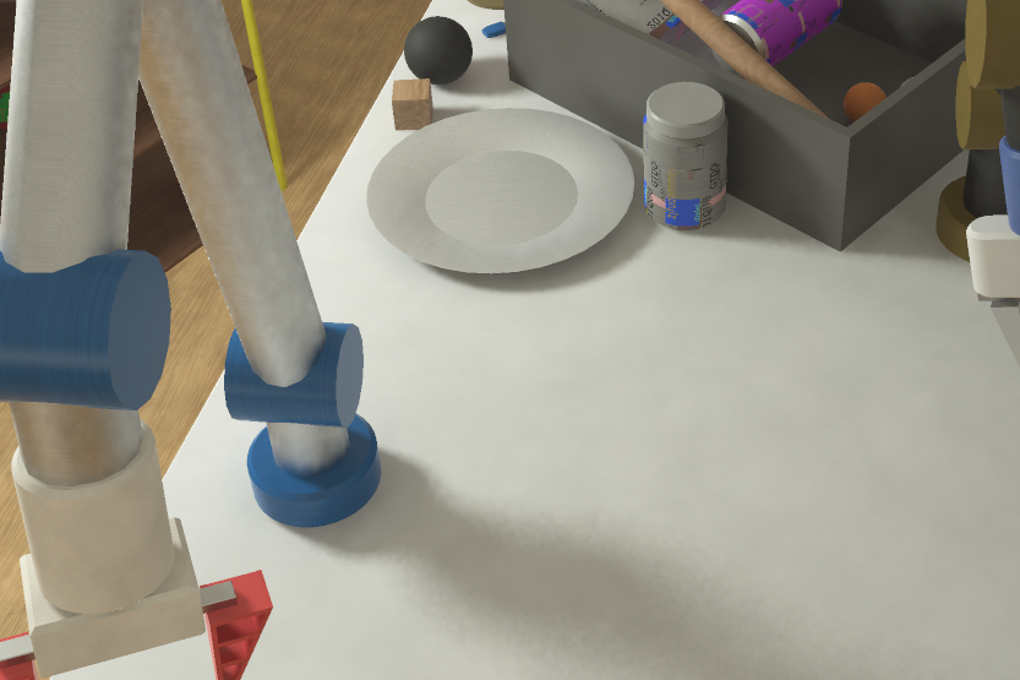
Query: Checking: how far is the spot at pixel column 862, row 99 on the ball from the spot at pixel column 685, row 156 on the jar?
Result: 0.23m.
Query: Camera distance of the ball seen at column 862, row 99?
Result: 1.46m.
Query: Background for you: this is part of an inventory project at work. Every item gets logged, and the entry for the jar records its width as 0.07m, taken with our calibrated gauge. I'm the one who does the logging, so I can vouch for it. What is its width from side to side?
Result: 0.07m.
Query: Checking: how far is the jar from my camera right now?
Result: 1.34m.
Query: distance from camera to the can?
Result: 1.46m.
